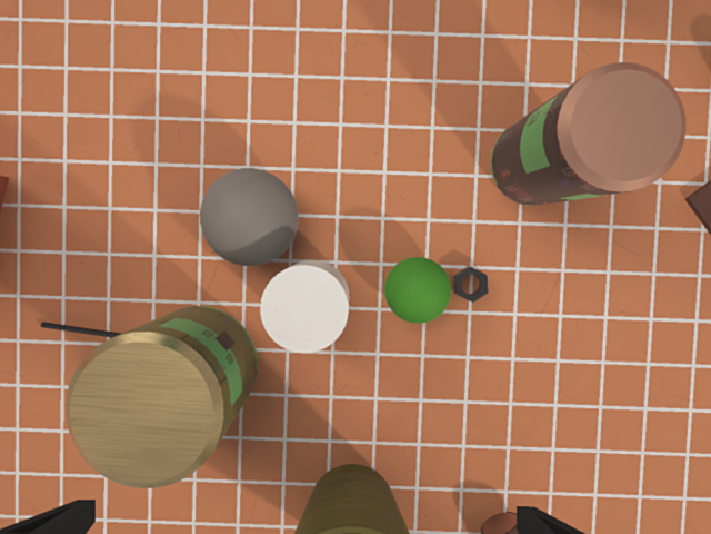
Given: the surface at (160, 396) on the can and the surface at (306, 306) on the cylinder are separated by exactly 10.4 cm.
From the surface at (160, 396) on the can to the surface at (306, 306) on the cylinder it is 10.4 cm.
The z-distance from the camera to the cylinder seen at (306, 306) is 39.4 cm.
